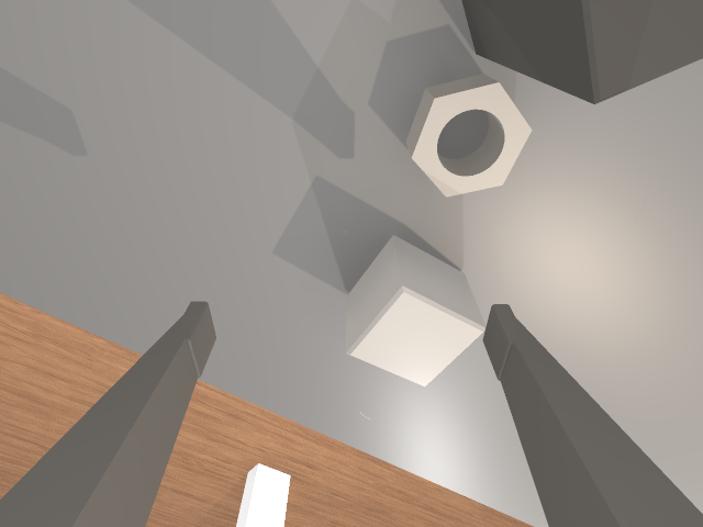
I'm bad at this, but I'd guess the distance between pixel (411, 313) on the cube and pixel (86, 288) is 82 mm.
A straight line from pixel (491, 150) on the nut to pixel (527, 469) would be 264 mm long.
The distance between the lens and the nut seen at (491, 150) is 158 mm.
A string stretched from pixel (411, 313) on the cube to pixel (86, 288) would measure 172 mm.
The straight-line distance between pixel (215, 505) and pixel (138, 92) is 2399 mm.
